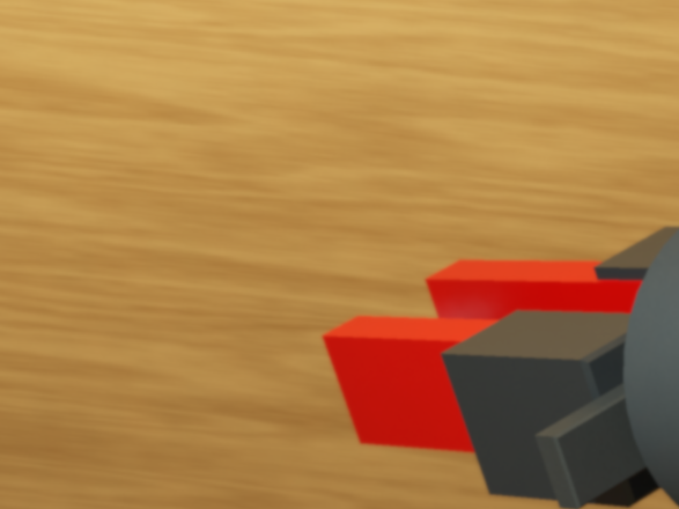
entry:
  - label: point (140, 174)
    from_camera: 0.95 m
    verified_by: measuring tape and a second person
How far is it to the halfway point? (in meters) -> It works out to 0.475 m.
